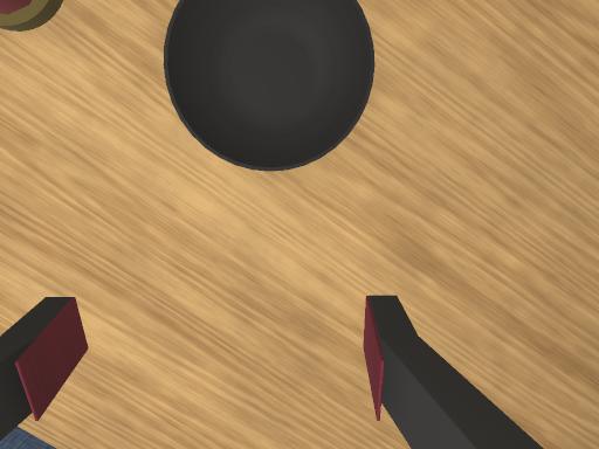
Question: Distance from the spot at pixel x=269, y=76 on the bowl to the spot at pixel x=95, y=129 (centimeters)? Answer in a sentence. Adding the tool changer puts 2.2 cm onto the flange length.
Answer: That's roughly 15.7 cm.

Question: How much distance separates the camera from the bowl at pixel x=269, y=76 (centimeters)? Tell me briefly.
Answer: About 36.3 cm from the camera.

